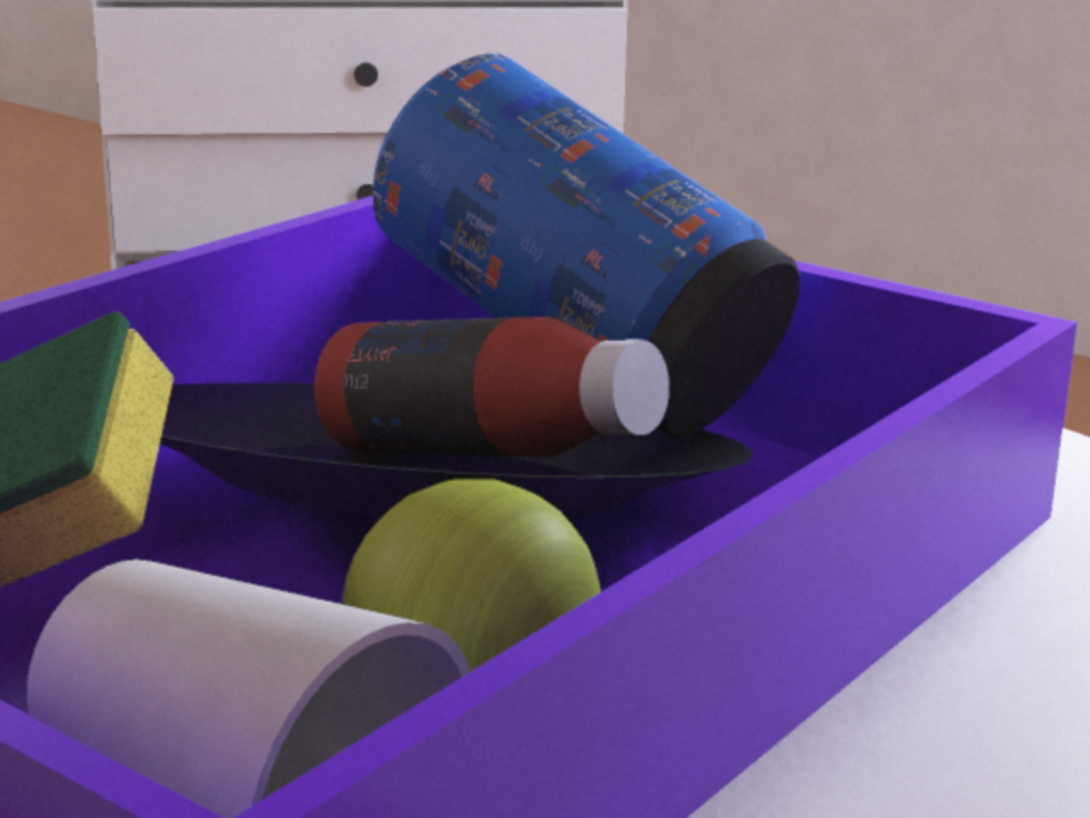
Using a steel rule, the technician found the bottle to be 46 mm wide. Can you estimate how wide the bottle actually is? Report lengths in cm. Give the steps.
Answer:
Actual size = 4.6 cm, as given
Answer: 4.6 cm
